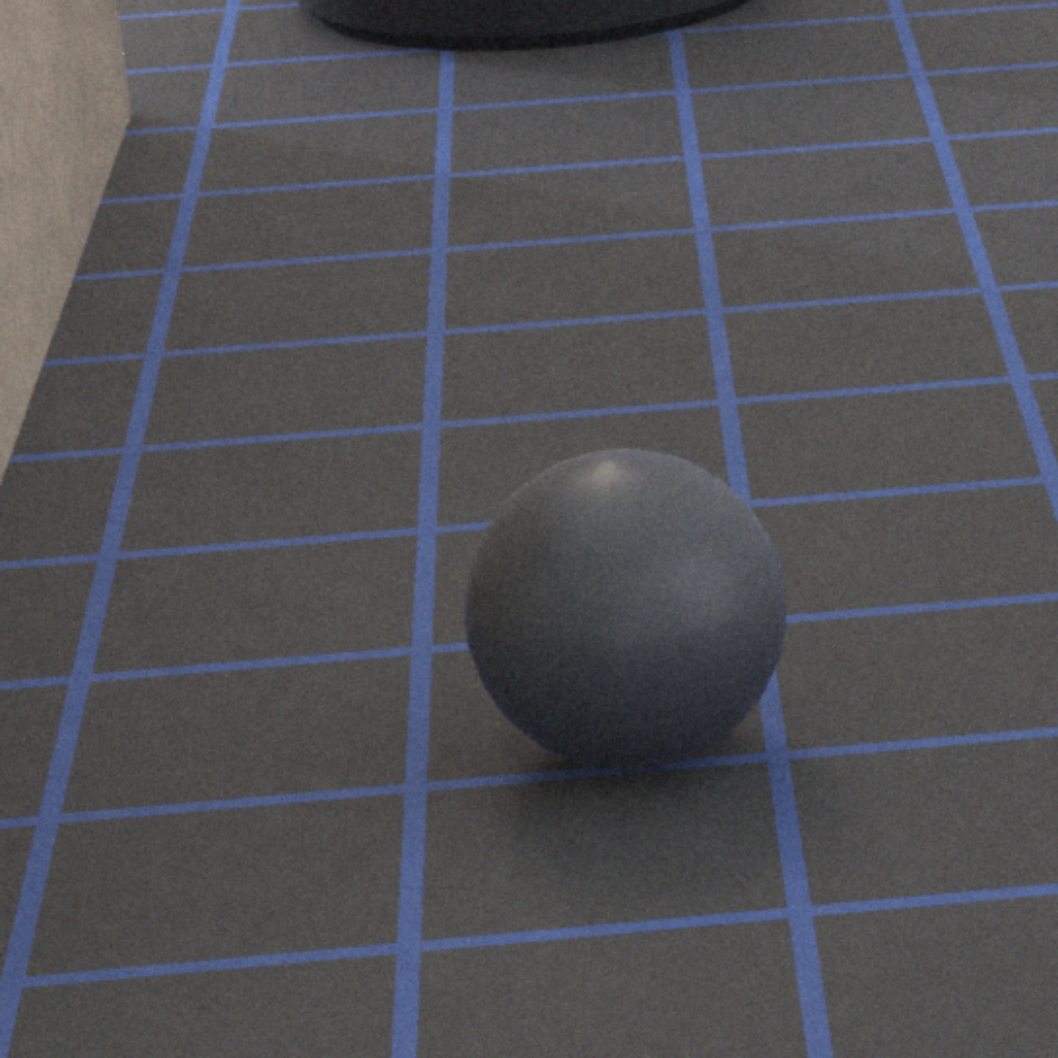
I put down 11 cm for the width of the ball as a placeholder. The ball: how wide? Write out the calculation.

Distance from the camera ≈ 53.8 cm
Opposite edges: (464, 609), (785, 609)
Span in the image = 785 - 464 = 321 px
Focal length ≈ 4410 px
True span = distance from the camera × span in the image / focal length = 53.8 × 321 / 4410 = 3.9 cm
